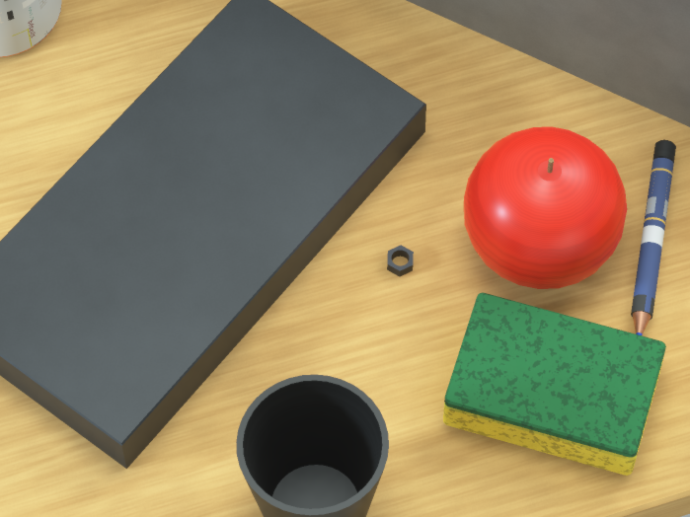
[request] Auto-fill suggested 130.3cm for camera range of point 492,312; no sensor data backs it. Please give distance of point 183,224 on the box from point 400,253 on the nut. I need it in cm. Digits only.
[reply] 11
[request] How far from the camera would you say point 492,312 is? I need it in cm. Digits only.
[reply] 122.2
